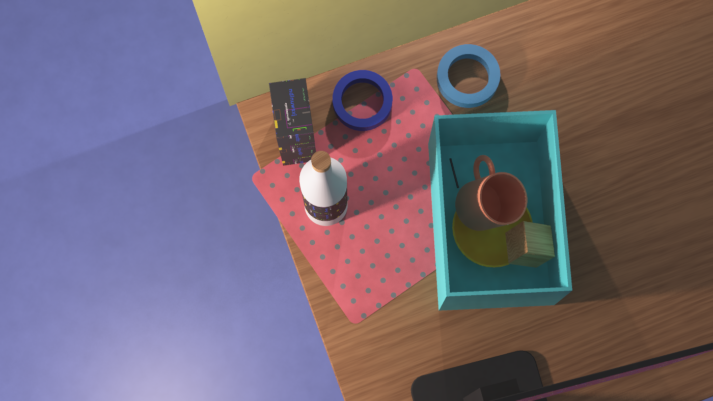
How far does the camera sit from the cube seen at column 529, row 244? Roughly 1.86 m
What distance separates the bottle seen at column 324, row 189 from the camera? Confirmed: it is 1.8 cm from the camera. That 1.8 cm doesn't fit this picture. I'd estimate 1.79 m.
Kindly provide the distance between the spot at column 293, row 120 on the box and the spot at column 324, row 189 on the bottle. Roughly 0.14 m
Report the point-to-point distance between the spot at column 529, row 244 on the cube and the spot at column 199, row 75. Roughly 1.35 m
